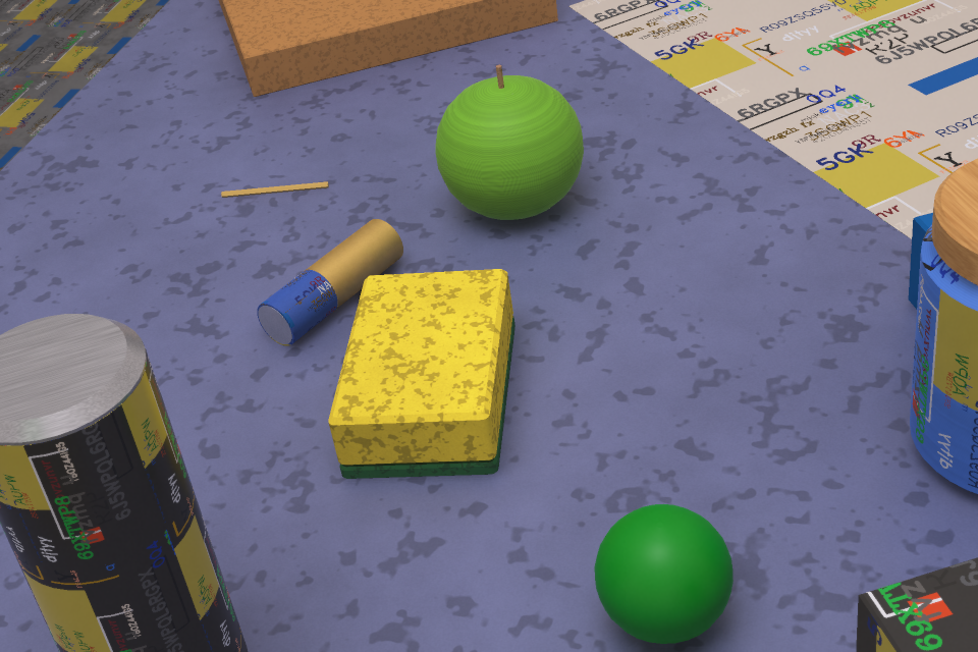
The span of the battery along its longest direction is 0.073 m.
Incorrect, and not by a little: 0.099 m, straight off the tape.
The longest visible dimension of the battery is 0.099 m.
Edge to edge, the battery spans 0.027 m.
